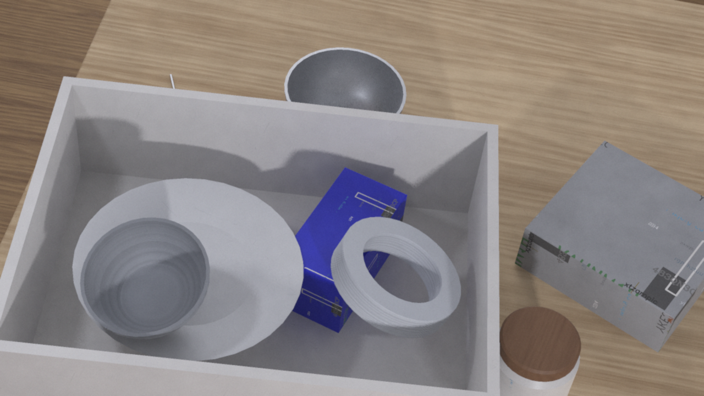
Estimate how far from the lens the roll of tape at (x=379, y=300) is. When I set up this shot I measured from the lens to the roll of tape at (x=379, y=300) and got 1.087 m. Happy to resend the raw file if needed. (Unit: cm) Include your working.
Distance from the camera ≈ 108.7 cm, as given
No estimate is needed, so the answer is 108.7 cm.
